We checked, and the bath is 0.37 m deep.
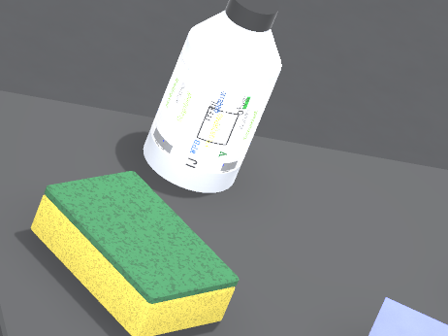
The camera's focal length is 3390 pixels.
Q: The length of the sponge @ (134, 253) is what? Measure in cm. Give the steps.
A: Depth: about 197.2 cm
Opposite edges: (65, 182), (202, 324)
Span in the image = sqrt((202 - 65)^2 + (324 - 182)^2) = 197 px
Physical span = depth * span in the image / focal length = 197.2 * 197 / 3390 = 11.5 cm
